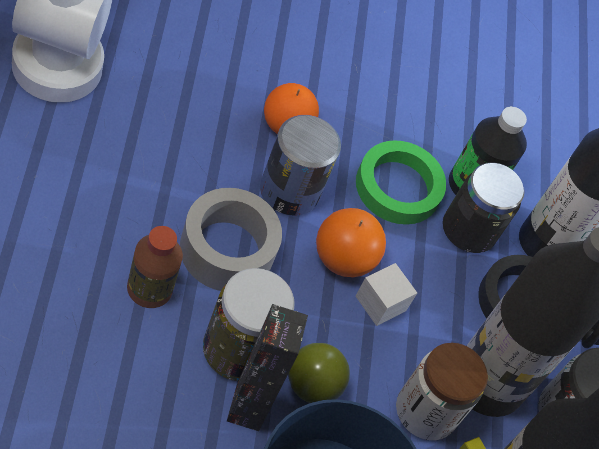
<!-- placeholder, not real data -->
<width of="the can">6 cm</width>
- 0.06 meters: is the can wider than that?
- yes
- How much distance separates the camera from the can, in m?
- 1.41 meters.
